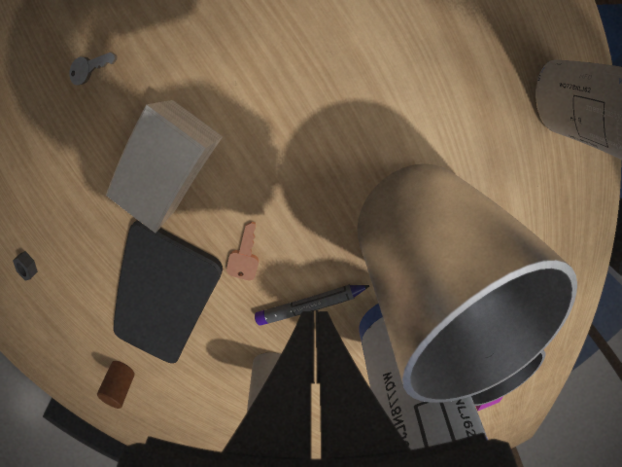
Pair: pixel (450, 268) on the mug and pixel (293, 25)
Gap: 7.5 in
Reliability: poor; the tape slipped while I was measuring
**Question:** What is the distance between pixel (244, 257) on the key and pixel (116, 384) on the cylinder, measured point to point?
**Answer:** A straight line from pixel (244, 257) on the key to pixel (116, 384) on the cylinder would be 9.3 in long.

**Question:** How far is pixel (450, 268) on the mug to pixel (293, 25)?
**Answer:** In the real scene, pixel (450, 268) on the mug and pixel (293, 25) are separated by 5.2 in, point to point.

